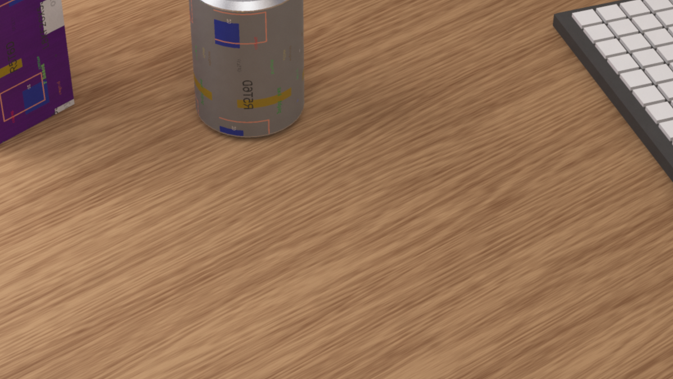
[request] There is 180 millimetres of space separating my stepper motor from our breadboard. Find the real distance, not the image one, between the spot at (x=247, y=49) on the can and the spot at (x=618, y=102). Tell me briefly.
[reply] Estimated: 259 millimetres.
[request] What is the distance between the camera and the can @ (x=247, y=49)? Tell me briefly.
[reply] Close to 1046 millimetres.
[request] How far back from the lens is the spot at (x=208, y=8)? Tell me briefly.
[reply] It's roughly 1034 millimetres from the lens.
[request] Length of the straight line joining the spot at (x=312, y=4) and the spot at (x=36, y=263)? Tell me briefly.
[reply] The distance is about 325 millimetres.
